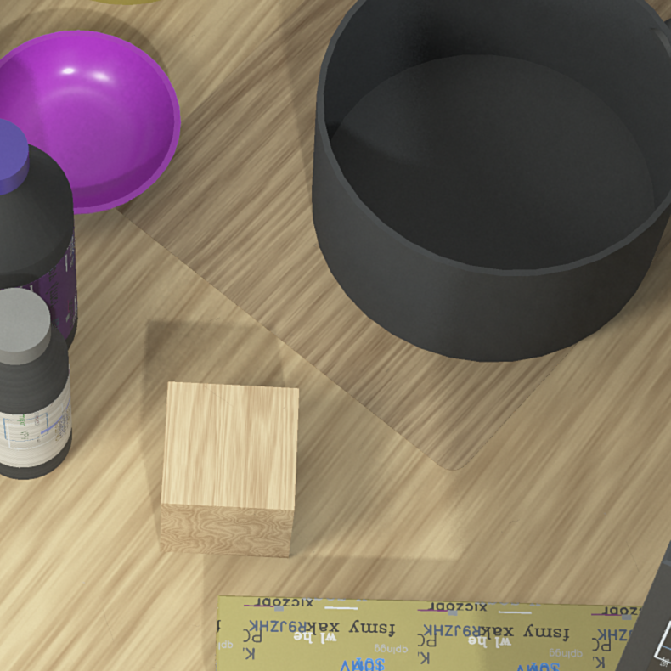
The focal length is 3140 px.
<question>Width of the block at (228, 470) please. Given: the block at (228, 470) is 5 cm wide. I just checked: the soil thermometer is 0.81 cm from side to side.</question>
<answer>5 cm</answer>
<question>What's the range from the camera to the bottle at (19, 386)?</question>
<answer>117 cm</answer>
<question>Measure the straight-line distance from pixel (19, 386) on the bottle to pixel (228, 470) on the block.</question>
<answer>9 cm</answer>
